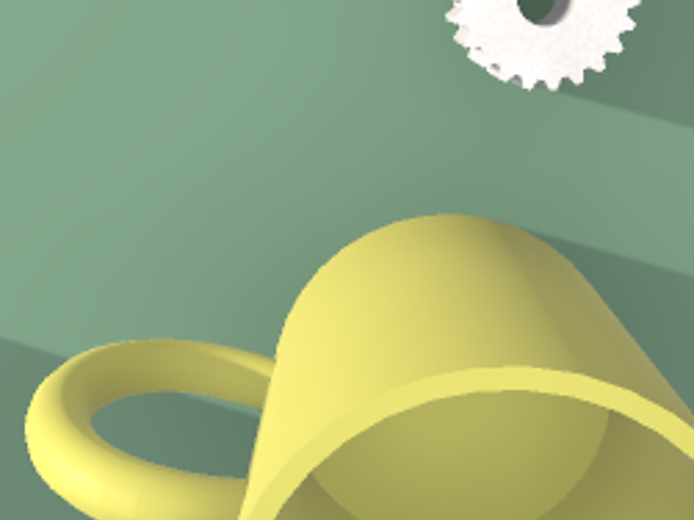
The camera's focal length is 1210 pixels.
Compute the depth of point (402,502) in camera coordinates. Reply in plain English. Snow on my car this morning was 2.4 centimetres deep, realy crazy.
It's 26 centimetres away.
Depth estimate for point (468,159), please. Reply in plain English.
Depth: 24.8 centimetres.
